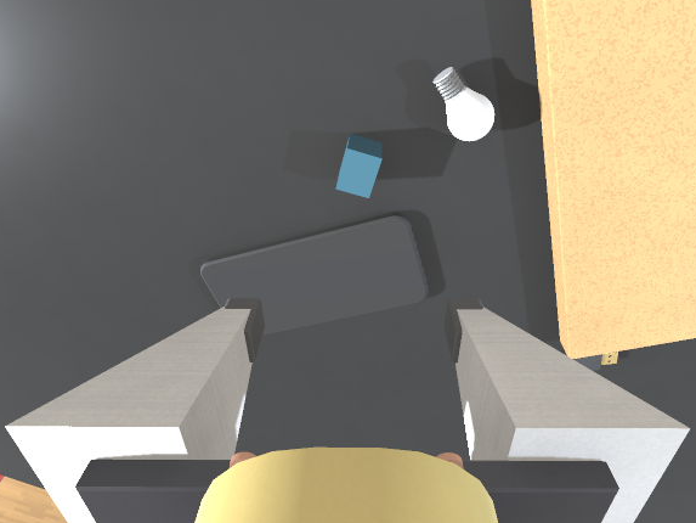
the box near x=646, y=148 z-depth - 8.6 inches
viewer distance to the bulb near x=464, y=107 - 8.4 inches
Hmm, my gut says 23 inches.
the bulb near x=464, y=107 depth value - 8.4 inches
